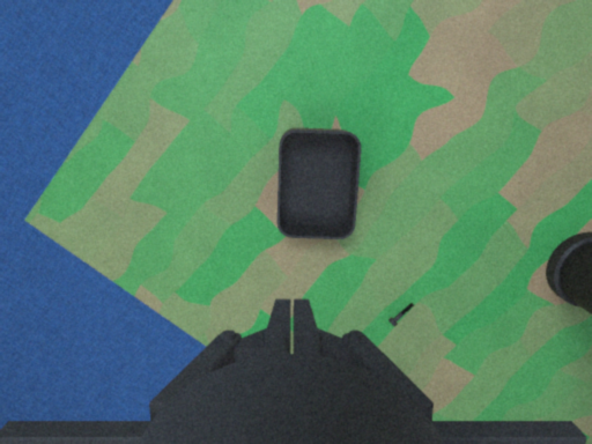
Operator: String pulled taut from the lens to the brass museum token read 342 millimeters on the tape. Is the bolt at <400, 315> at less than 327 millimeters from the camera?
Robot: Nope
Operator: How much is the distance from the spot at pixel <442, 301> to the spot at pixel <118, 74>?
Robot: About 1067 millimeters, straight-line.
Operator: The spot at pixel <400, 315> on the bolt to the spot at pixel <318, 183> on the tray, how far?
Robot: About 193 millimeters apart.
